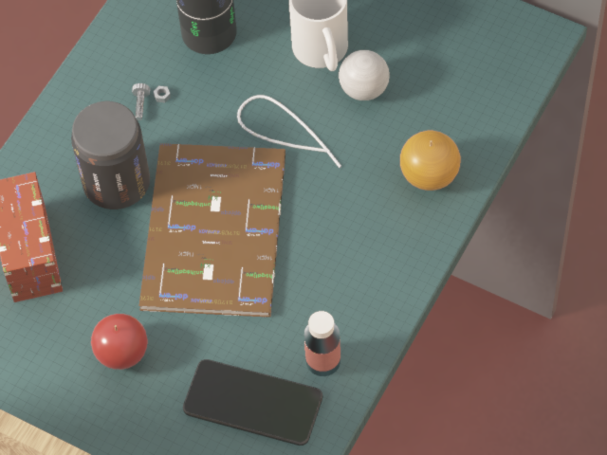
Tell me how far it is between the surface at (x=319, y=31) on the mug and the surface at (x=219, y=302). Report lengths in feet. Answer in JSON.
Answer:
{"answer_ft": 1.3}
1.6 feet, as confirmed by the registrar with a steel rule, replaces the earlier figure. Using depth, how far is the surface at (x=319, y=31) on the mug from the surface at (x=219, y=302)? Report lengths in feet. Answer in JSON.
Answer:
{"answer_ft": 1.6}
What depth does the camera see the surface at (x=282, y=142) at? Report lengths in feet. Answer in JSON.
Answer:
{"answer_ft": 10.8}
